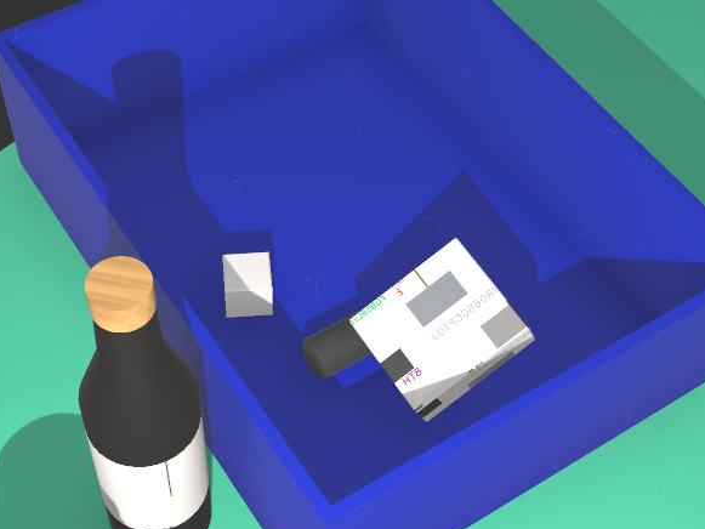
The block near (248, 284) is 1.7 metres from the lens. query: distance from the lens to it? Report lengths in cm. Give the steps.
Depth ≈ 170.0 cm (given)
Answer: 170.0 cm
